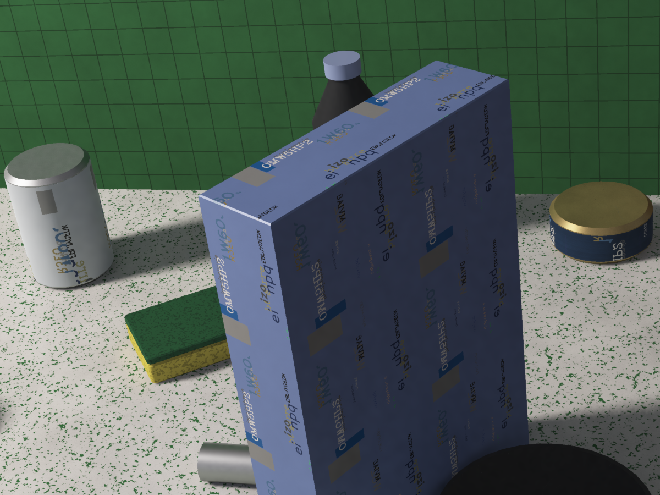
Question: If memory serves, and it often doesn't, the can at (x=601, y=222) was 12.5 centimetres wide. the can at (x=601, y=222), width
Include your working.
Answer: Distance from the camera ≈ 108.6 cm
Edge pixels: (550, 222), (652, 222)
Apparent span = 652 − 550 = 102 px
Focal length ≈ 1310 px
True span = distance from the camera × apparent span ÷ focal length = 108.6 × 102 ÷ 1310 = 8.5 cm
